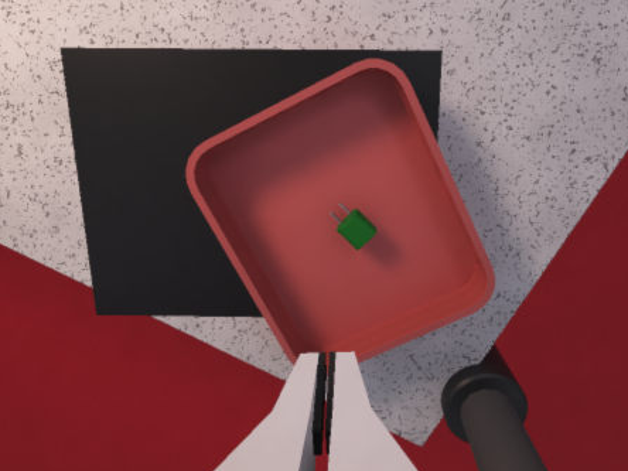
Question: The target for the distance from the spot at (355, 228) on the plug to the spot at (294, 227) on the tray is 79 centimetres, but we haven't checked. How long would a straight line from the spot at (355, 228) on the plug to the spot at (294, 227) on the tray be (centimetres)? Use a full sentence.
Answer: The segment joining the spot at (355, 228) on the plug and the spot at (294, 227) on the tray has a length of 6.6 centimeters.

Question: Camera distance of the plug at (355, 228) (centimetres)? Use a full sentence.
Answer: Relative to the camera, the plug at (355, 228) sits at a depth of 39.3 centimeters.

